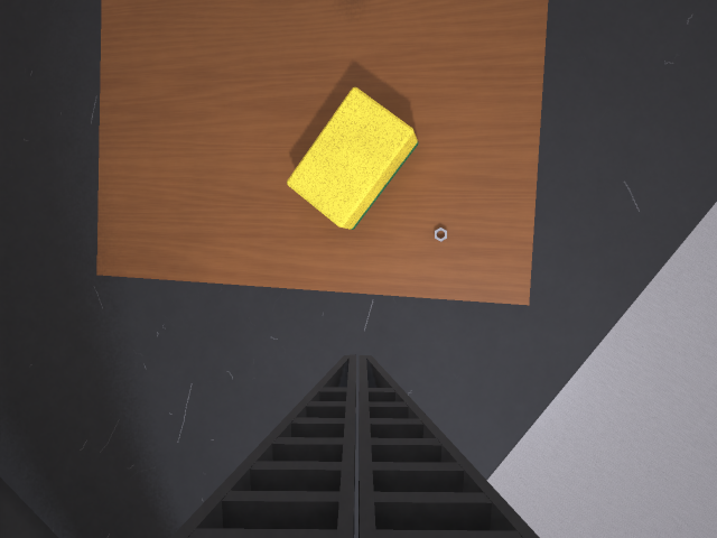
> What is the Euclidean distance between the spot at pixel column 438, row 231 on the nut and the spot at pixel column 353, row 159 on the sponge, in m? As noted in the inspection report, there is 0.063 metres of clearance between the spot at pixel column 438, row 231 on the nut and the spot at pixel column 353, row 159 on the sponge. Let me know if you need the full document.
0.063 metres
